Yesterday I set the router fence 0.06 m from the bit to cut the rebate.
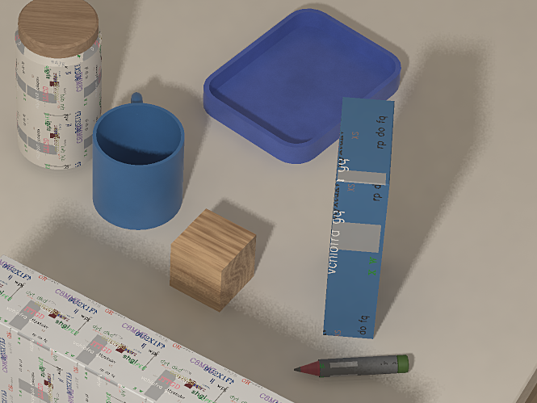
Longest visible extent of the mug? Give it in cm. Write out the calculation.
Depth ≈ 259.9 cm
Edge pixels: (137, 229), (139, 93)
Size in pixels = √((139 - 137)² + (229 - 93)²) = 136 px
Focal length ≈ 3000 px
True size = depth × size in pixels / focal length = 259.9 × 136 / 3000 = 11.8 cm
